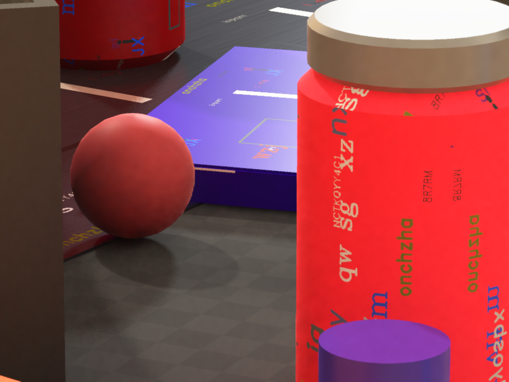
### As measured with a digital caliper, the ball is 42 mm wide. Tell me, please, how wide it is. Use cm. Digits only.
4.2

